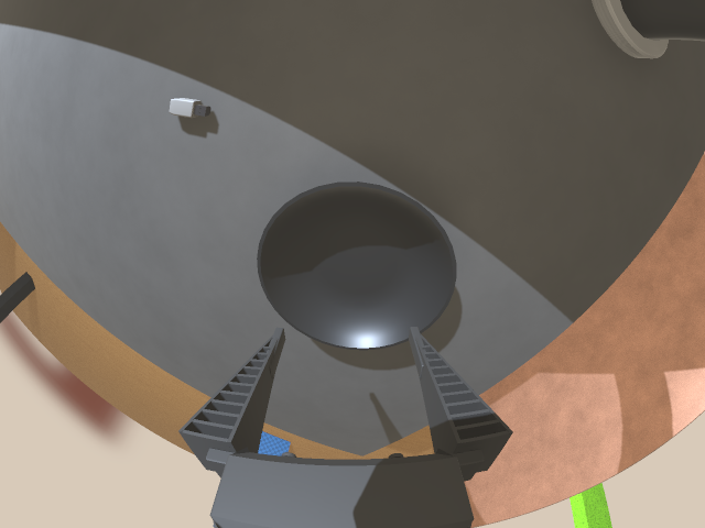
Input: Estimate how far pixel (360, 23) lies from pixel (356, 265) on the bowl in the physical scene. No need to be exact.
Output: approximately 0.19 m
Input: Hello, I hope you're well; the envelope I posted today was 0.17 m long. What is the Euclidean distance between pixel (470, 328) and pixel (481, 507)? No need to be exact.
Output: approximately 0.49 m
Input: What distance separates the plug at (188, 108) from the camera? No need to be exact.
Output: approximately 0.17 m
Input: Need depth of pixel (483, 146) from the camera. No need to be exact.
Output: approximately 0.18 m
